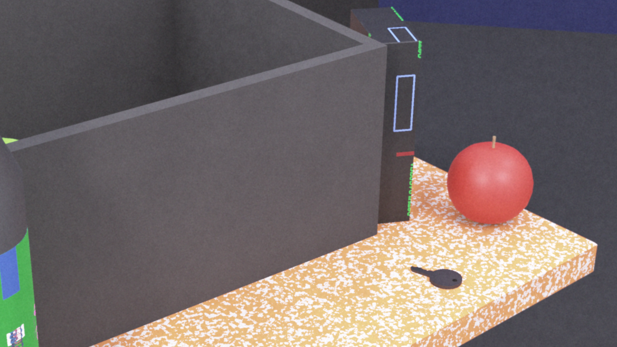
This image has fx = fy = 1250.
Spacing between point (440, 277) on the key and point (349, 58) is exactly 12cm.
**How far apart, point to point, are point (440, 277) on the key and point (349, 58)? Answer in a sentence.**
As the crow flies, point (440, 277) on the key to point (349, 58) is 12cm.

